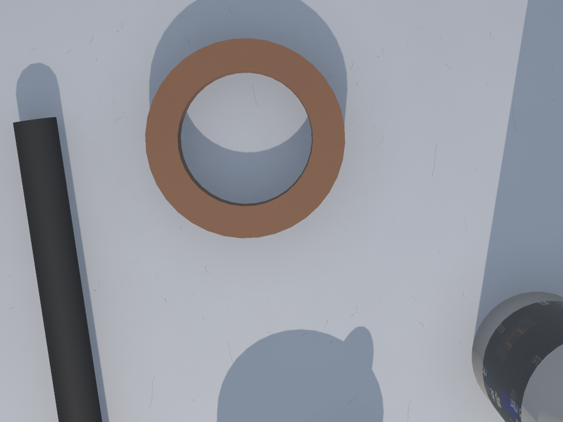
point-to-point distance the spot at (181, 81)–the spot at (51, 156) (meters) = 0.085
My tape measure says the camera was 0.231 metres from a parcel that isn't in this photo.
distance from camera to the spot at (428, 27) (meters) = 0.719
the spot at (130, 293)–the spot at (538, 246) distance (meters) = 0.24
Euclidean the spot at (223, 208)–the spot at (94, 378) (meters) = 0.124
